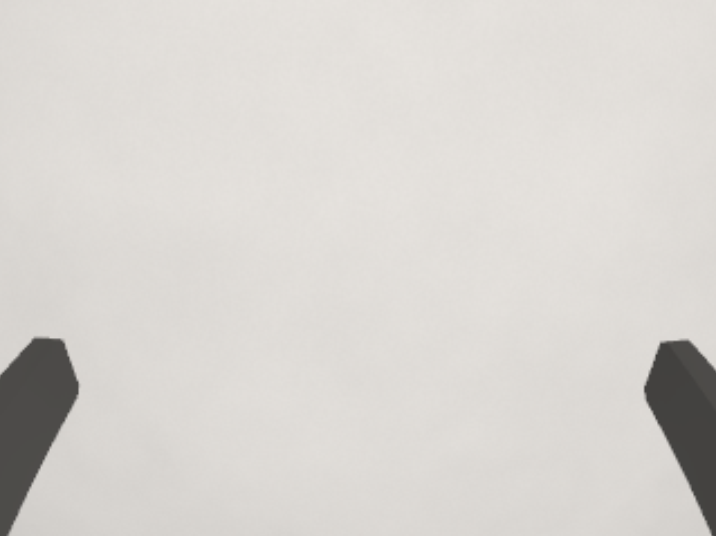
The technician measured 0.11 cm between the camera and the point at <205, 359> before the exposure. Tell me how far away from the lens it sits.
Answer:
It looks closer to 0.111 m, so I'd double-check that 0.11 cm.
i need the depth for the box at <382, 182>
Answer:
0.1 m.
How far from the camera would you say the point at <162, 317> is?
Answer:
0.108 m.
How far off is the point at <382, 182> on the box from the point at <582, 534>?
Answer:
0.111 m.
